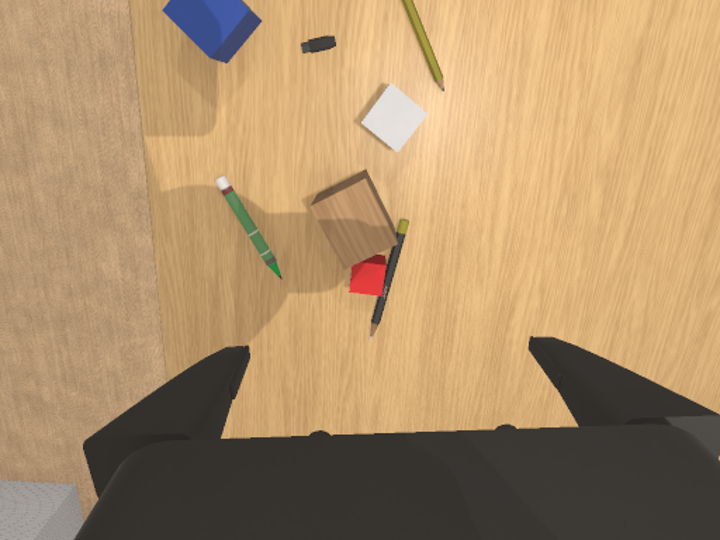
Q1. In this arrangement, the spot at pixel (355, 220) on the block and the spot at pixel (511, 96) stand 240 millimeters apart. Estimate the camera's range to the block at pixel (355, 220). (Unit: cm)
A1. 52.2 centimeters

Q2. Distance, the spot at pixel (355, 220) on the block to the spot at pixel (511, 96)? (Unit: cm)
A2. 24 centimeters

